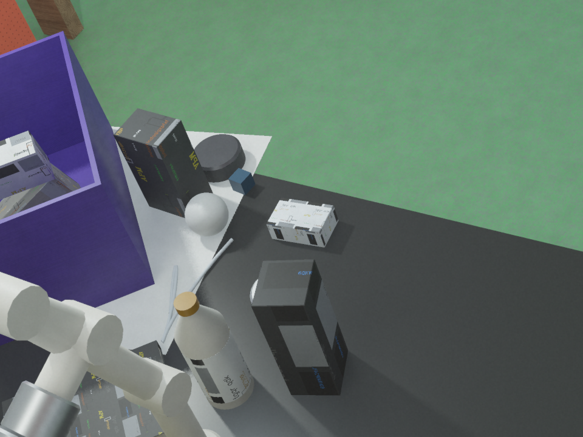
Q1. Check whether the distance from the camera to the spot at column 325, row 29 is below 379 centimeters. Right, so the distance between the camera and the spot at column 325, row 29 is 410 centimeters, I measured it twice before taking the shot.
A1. nope

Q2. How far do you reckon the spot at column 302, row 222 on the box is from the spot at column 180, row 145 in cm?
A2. 26

